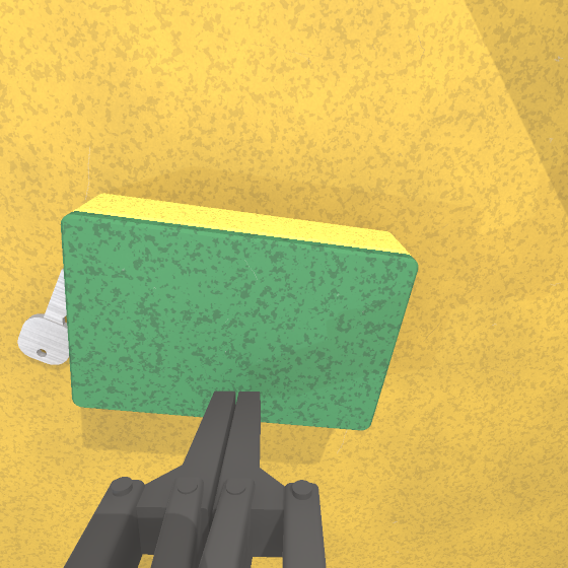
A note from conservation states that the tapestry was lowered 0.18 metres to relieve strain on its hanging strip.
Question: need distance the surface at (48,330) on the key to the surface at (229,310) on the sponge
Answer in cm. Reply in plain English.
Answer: The direct distance between the surface at (48,330) on the key and the surface at (229,310) on the sponge works out to 8.5cm.

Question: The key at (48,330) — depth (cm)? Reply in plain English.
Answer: In camera coordinates, the key at (48,330) has a depth of 17.2cm.

